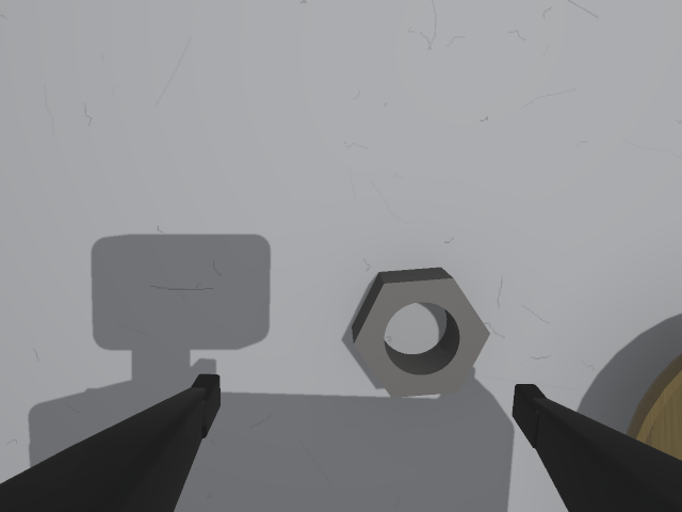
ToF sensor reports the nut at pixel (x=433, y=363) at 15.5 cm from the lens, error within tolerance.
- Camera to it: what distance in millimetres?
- It's 155 millimeters.
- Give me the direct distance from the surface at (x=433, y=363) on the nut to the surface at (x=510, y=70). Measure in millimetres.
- 85 millimeters
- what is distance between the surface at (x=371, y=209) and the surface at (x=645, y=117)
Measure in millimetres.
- Straight line: 82 millimeters.
